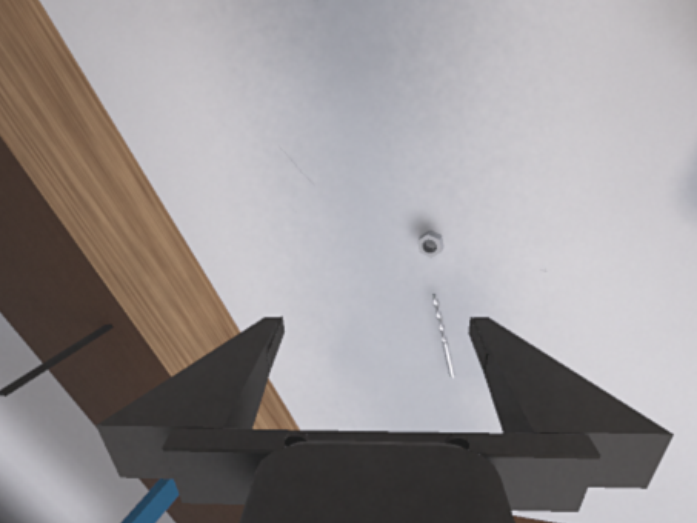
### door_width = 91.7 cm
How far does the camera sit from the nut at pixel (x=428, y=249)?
20.6 cm

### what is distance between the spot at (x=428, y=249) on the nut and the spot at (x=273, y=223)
11.2 cm

